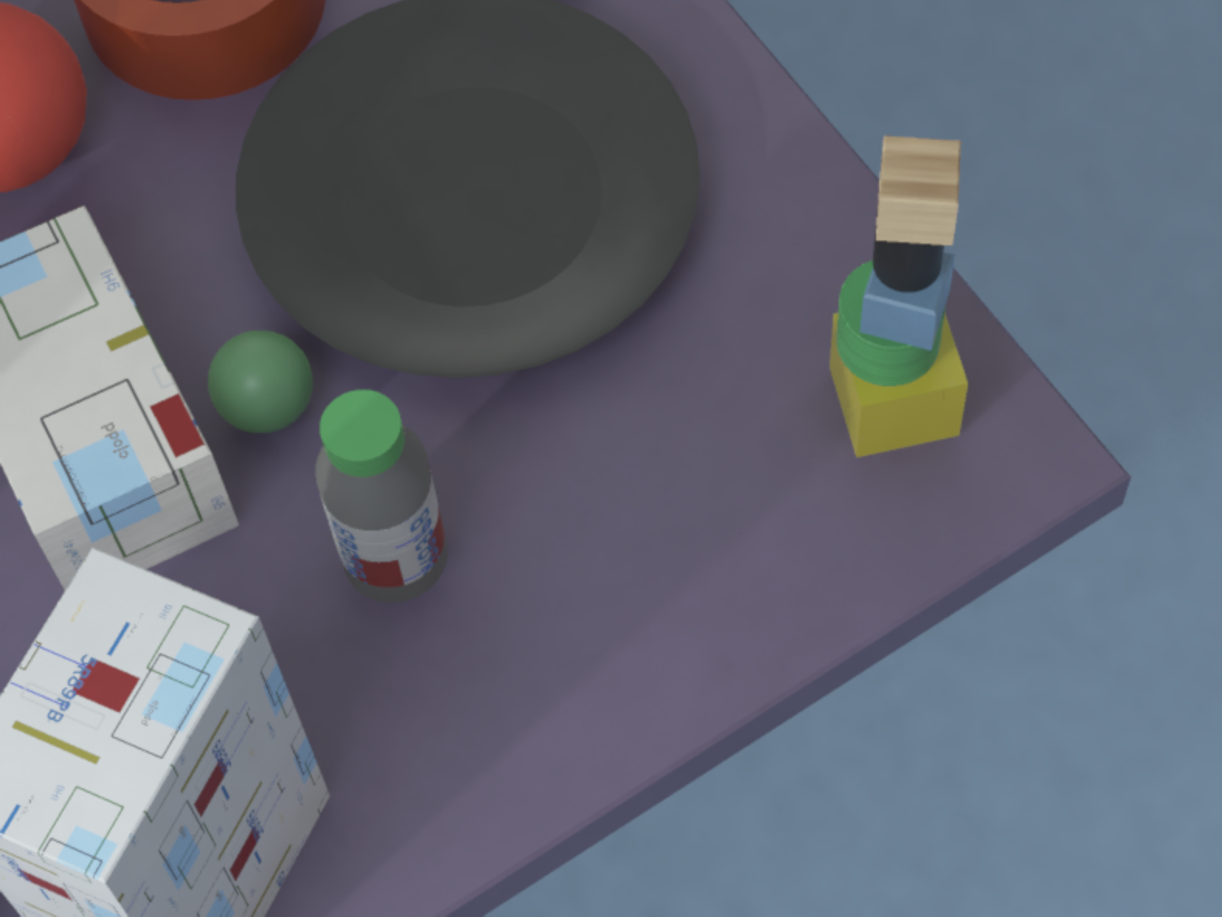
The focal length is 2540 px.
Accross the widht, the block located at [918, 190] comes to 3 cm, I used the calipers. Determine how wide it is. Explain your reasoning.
Physical size ≈ 3.0 cm, as given
So the width is 3.0 cm.
